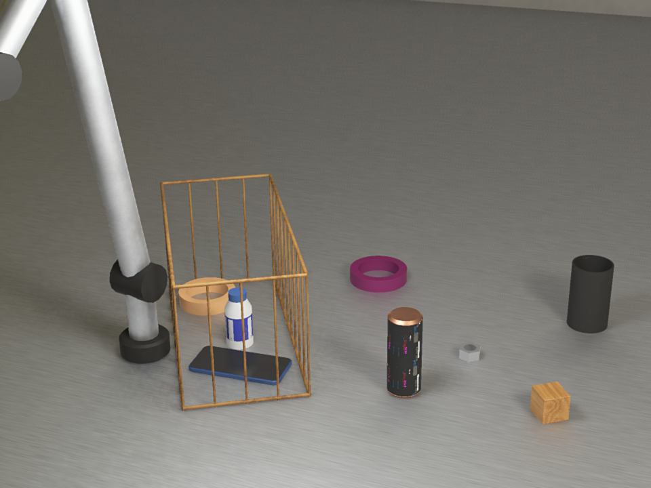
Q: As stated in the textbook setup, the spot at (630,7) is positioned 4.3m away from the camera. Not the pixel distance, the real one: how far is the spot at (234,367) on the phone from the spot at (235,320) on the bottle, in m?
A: Straight line: 0.1m.
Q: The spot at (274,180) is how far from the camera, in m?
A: 2.7m.
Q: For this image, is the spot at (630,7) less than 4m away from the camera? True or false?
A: False
